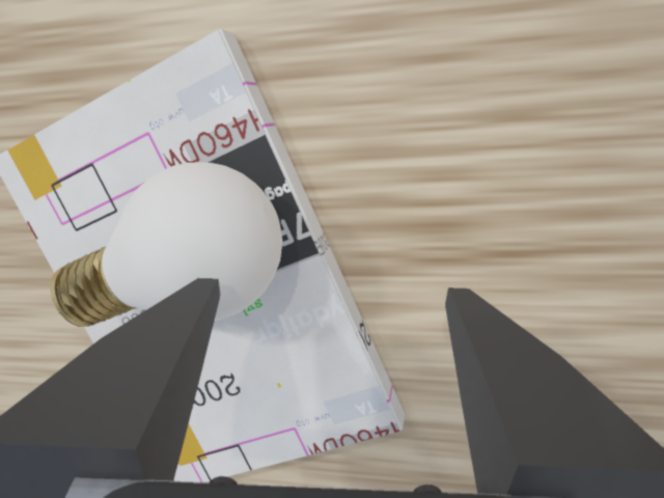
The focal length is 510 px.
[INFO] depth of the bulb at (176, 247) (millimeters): 151
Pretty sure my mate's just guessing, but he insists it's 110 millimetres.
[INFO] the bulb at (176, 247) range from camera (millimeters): 151
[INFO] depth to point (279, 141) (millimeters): 201
